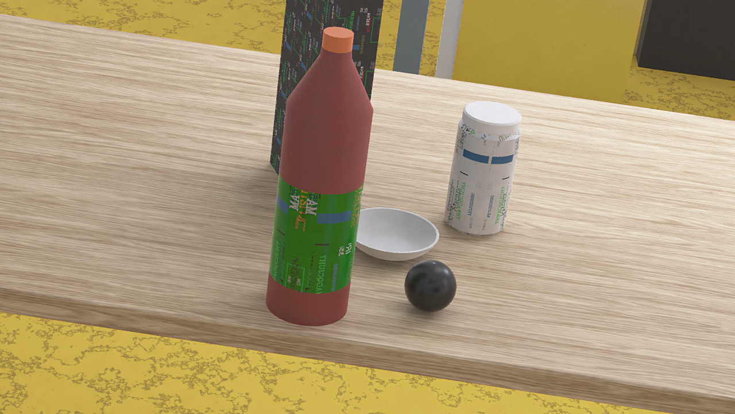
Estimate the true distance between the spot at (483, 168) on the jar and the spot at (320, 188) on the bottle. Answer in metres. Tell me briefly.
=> They're about 0.32 metres apart.
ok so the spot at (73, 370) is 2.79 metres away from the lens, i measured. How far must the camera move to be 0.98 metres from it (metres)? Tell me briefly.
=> Going by the figure you gave, it's 1.81 metres.
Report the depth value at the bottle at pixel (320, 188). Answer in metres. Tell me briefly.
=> The depth is 1.49 metres.
